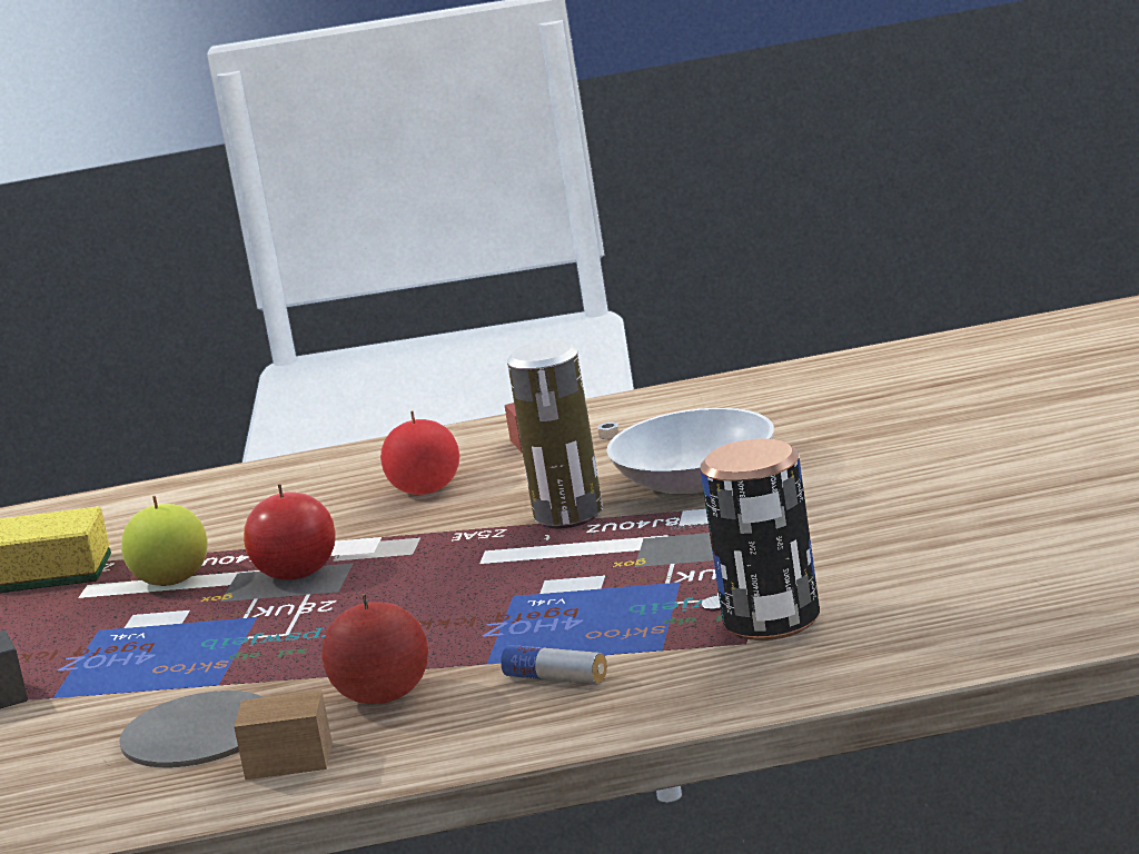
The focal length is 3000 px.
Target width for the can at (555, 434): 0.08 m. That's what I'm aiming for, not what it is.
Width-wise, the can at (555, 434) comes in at 0.05 m.
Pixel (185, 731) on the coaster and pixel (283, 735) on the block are 0.11 m apart.
